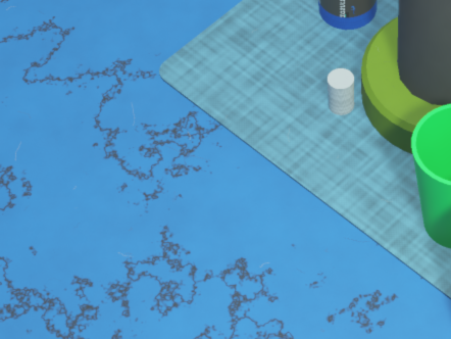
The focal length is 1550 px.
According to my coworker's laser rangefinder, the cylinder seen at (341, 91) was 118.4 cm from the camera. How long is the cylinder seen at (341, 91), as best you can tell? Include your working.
Depth = 118.4 cm, as given
Edges: (340, 68), (340, 114)
Apparent span = 114 − 68 = 46 px
Real span = depth × apparent span / focal length = 118.4 × 46 / 1550 = 3.5 cm
